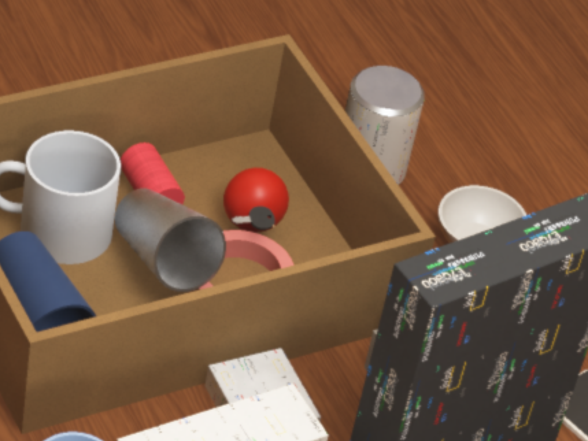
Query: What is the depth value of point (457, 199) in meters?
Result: ~2.27 metres.
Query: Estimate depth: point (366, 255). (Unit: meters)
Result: ~2.06 metres.
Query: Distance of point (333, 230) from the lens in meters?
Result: ~2.25 metres.
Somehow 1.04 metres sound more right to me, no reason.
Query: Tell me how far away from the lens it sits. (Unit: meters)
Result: ~2.25 metres.
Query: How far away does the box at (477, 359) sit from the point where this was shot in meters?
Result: ~1.88 metres.
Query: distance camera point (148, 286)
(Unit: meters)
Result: ~2.16 metres.
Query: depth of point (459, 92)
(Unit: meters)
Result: ~2.43 metres.
